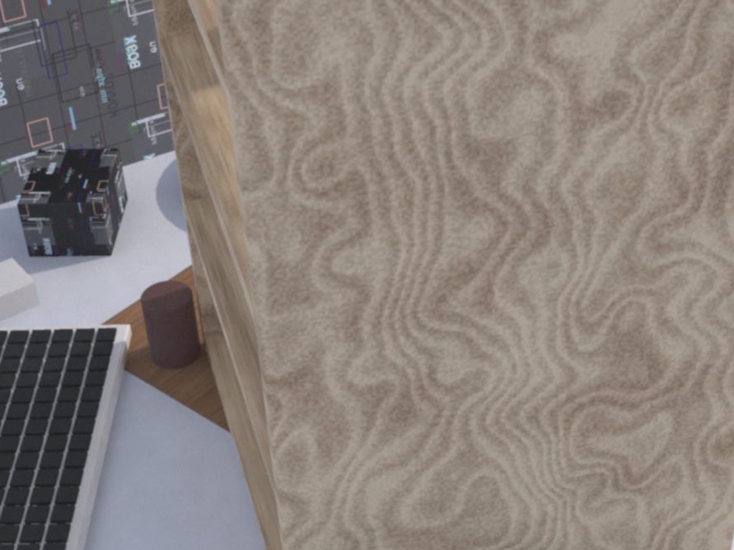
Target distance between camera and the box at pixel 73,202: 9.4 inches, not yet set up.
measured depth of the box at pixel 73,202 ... 52 inches
